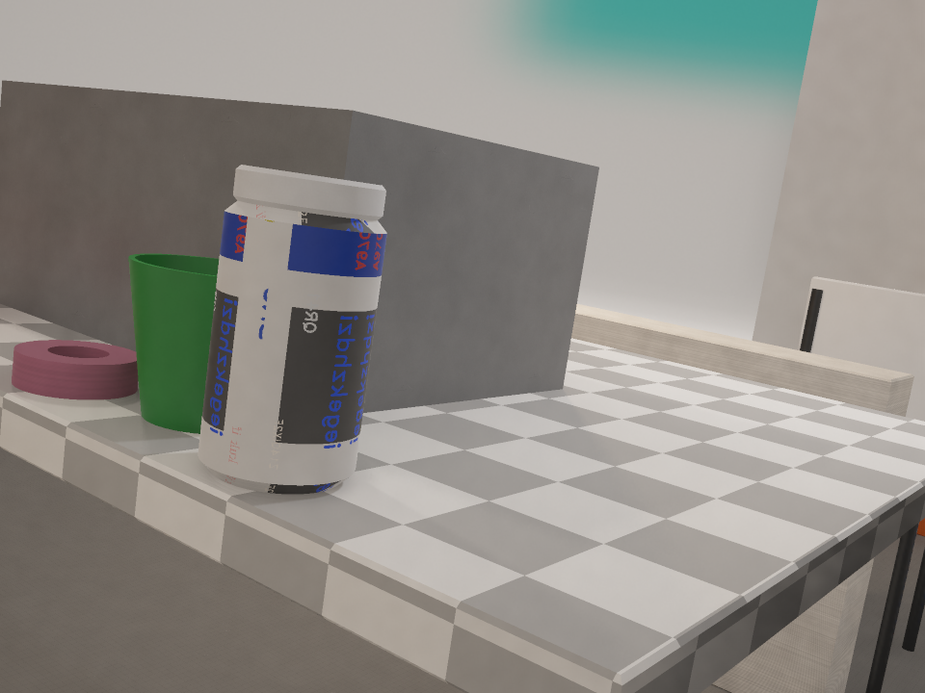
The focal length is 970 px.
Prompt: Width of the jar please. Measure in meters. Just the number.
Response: 0.067

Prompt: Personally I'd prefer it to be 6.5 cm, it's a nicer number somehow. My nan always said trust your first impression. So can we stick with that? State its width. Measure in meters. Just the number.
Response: 0.067

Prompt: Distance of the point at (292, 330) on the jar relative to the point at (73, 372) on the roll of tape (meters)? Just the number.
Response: 0.178

